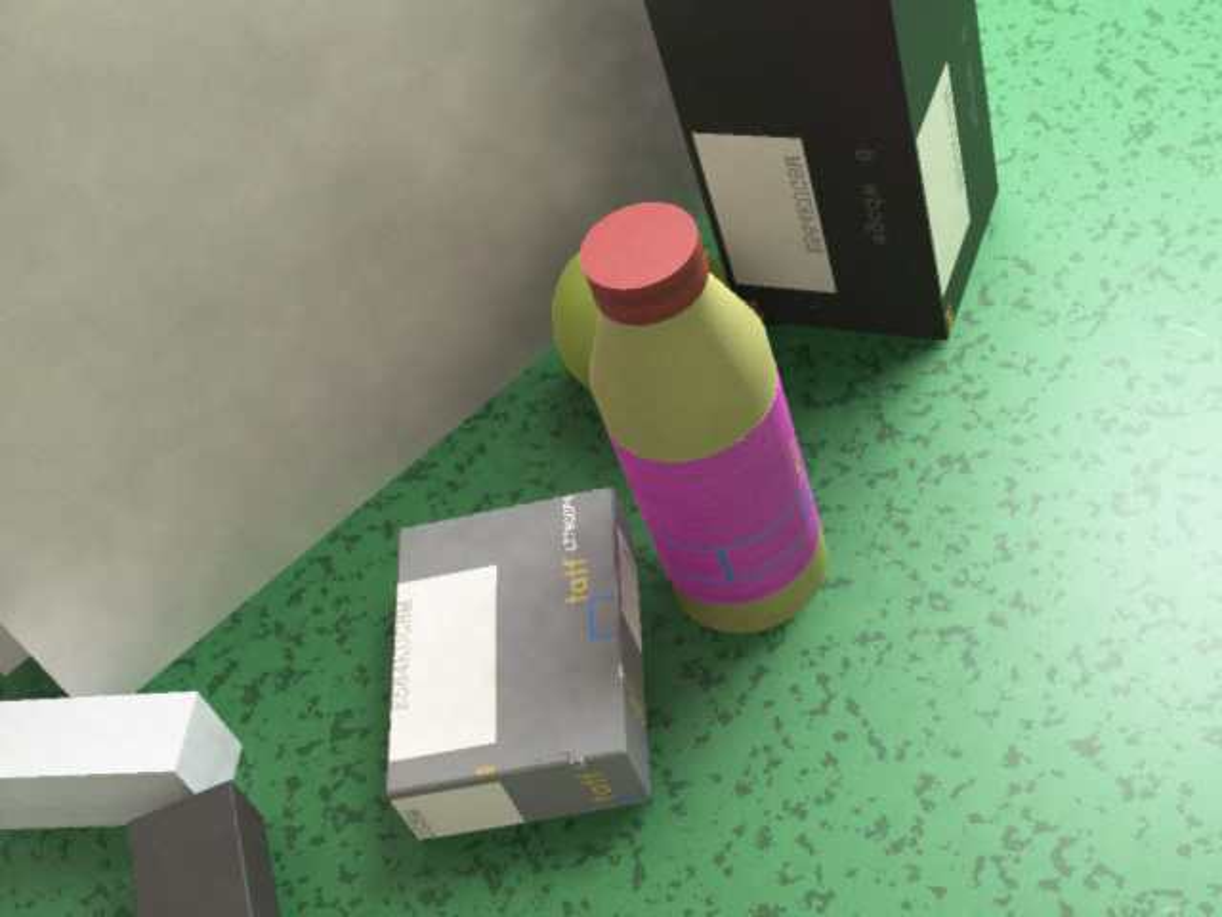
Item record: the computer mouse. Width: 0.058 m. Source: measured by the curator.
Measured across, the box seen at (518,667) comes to 0.072 m.
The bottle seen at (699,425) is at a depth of 0.441 m.
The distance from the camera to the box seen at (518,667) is 0.49 m.
